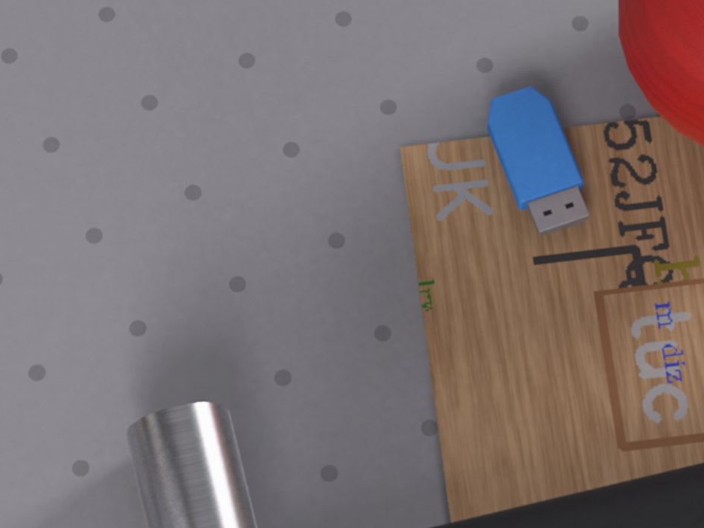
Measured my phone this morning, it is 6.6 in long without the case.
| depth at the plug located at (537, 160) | 35.3 in |
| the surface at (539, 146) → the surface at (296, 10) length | 3.1 in |
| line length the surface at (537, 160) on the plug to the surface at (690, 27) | 2.6 in |
